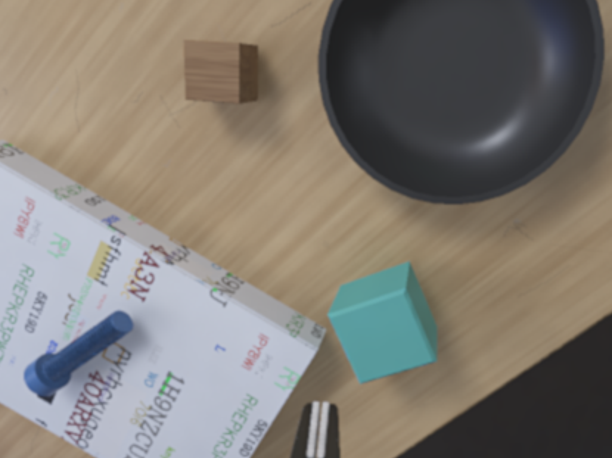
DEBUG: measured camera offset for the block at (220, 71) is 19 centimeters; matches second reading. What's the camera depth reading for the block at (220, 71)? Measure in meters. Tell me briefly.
The block at (220, 71) sits 0.19 m from the camera.

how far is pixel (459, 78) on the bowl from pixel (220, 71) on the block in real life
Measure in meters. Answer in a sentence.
Taking depth into account, pixel (220, 71) on the block and pixel (459, 78) on the bowl are 0.084 m apart.

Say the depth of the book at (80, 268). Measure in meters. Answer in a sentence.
In camera coordinates, the book at (80, 268) has a depth of 0.229 m.

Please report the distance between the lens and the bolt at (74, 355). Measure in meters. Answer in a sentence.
Seen from the camera, the bolt at (74, 355) lies at a depth of 0.227 m.

